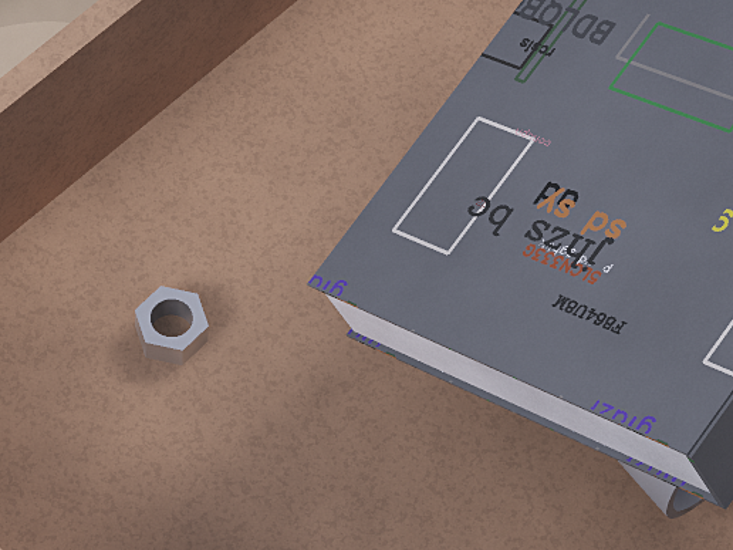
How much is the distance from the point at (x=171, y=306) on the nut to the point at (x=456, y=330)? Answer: approximately 126 mm
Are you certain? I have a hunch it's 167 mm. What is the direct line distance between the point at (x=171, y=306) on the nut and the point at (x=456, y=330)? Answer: approximately 126 mm
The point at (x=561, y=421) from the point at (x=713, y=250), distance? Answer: approximately 62 mm
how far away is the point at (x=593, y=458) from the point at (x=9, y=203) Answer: approximately 187 mm
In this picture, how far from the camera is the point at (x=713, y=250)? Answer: approximately 889 mm
